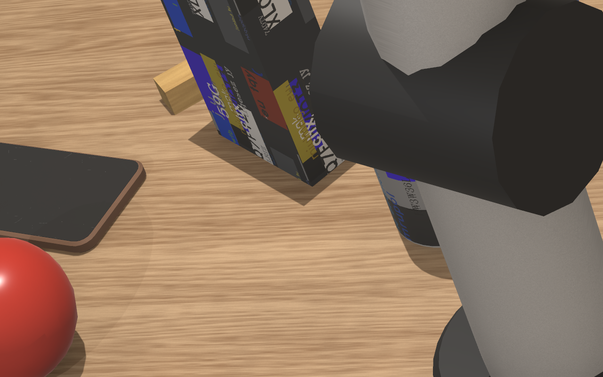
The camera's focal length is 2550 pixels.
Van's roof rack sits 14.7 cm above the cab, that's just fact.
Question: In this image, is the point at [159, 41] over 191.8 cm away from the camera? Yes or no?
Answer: No

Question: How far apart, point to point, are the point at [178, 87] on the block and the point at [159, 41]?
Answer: 7.5 cm

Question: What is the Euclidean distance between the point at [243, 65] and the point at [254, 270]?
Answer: 10.8 cm

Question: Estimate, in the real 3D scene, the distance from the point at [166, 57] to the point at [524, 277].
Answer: 44.9 cm

